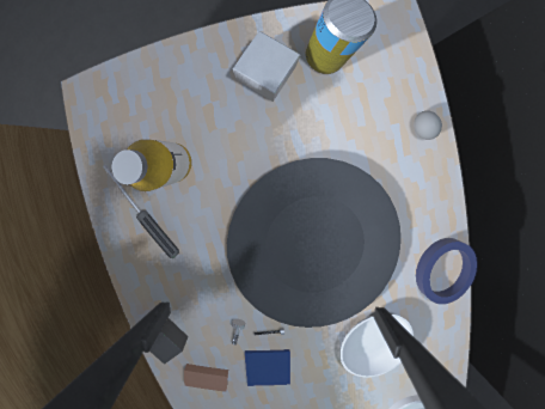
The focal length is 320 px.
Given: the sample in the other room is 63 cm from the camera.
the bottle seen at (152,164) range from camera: 27 cm.
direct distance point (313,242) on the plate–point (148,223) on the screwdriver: 22 cm.
